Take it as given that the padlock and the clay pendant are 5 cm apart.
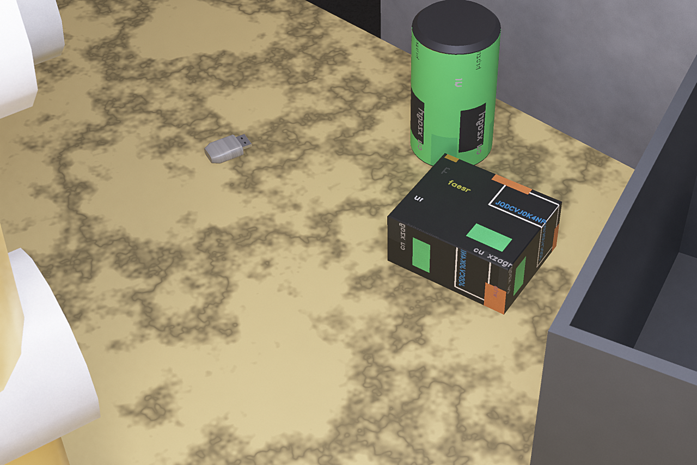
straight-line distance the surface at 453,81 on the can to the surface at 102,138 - 30 cm
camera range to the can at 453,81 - 93 cm
